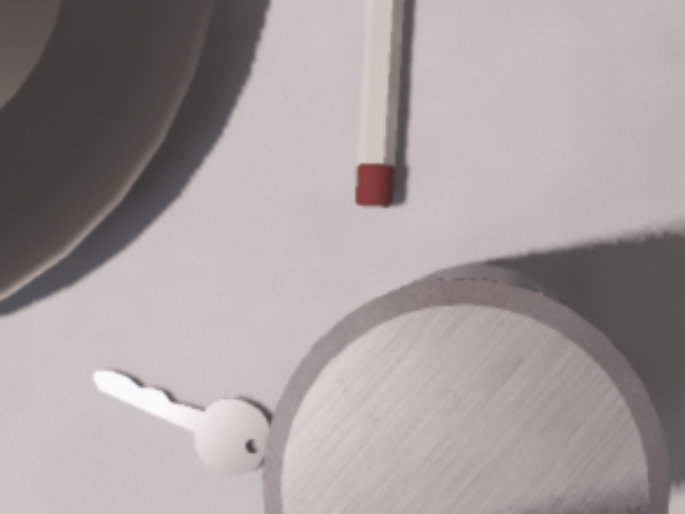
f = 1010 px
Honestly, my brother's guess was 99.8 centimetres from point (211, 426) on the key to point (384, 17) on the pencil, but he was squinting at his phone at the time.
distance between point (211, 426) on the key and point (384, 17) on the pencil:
12.3 centimetres
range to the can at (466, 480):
16 centimetres
